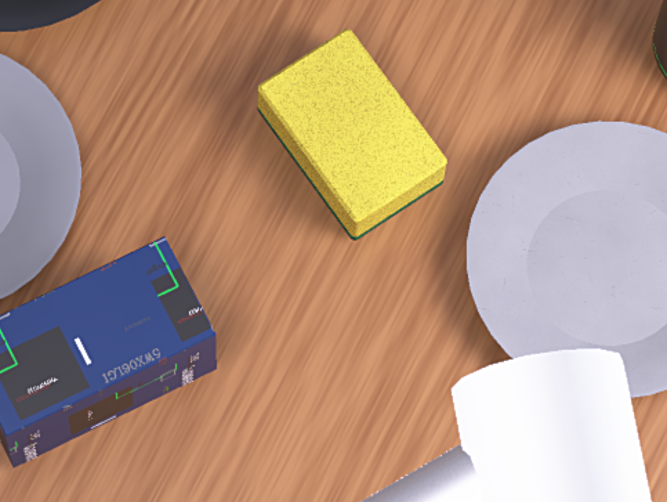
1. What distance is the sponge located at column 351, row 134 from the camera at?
roughly 2.05 m
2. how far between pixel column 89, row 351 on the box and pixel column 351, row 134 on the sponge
roughly 0.21 m
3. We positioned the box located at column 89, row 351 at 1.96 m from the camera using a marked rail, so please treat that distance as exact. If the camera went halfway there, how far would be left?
0.98 m
